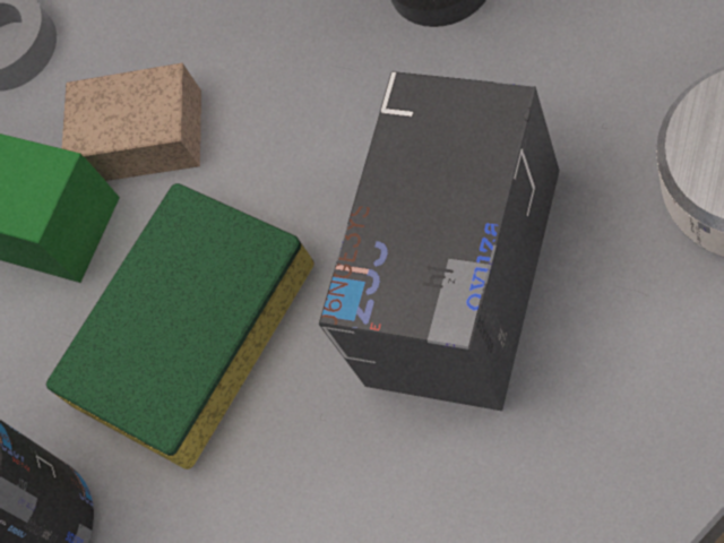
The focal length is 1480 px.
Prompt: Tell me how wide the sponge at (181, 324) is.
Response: 79 millimetres

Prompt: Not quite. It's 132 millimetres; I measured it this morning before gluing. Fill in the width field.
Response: 132 millimetres

